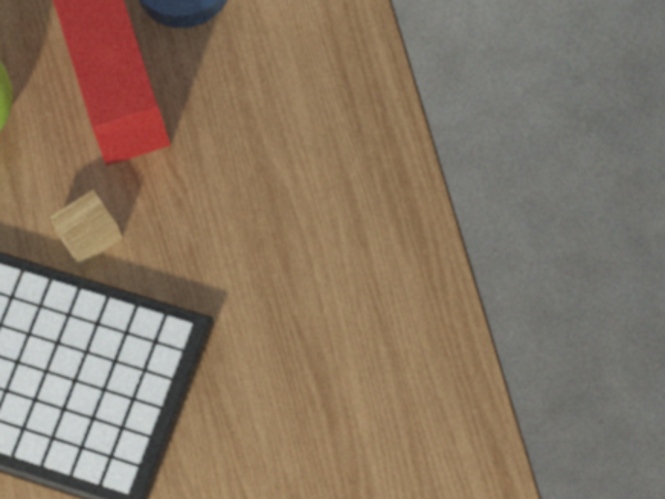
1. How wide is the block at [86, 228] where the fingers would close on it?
Just about 0.03 m.
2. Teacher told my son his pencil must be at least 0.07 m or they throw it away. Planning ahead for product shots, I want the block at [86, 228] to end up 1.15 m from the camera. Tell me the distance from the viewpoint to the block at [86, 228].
About 1.83 m from the camera.
